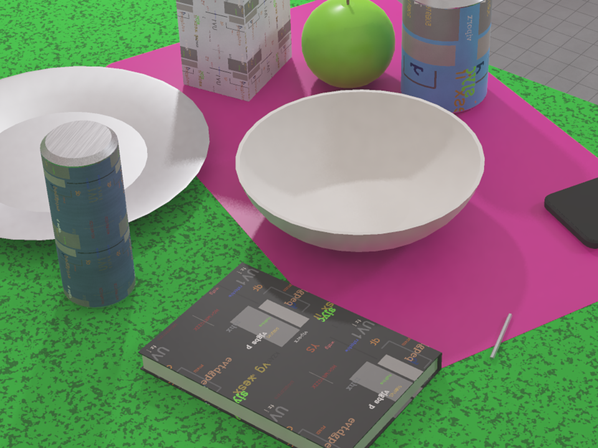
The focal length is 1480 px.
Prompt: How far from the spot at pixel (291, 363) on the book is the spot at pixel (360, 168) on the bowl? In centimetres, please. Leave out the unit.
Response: 24.2

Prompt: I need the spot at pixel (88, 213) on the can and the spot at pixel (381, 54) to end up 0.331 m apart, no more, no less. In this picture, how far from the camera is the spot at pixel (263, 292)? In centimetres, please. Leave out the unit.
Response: 105.6

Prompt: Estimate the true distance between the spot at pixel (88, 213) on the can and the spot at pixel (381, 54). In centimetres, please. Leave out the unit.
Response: 35

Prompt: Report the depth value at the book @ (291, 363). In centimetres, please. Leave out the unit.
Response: 99.8

